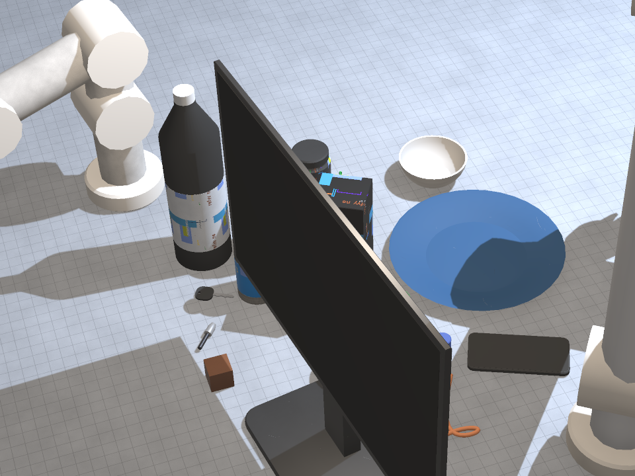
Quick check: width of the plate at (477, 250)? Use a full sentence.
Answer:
The true width of the plate at (477, 250) is 0.26 metres.
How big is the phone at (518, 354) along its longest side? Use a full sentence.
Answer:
Along its longest axis, the phone at (518, 354) measures 0.14 metres.
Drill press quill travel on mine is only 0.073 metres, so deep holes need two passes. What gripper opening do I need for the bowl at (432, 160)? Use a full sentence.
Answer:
The span of the bowl at (432, 160) from edge to edge is 0.11 metres.
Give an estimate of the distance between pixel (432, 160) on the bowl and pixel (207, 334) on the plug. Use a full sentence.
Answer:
A straight line from pixel (432, 160) on the bowl to pixel (207, 334) on the plug would be 0.51 metres long.
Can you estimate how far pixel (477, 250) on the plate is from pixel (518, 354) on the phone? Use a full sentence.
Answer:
The distance from pixel (518, 354) on the phone to pixel (477, 250) on the plate is 0.22 metres.
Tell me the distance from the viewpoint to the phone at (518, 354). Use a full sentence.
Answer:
The z-distance from the camera to the phone at (518, 354) is 1.97 metres.
